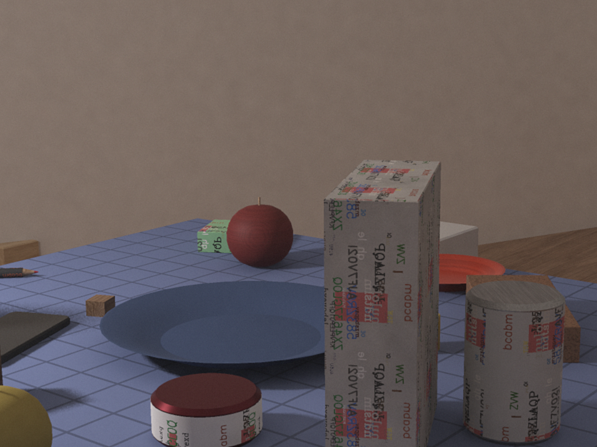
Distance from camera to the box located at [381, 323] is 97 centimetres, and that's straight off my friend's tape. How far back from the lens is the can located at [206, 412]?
108.2 centimetres

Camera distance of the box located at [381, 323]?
97 centimetres

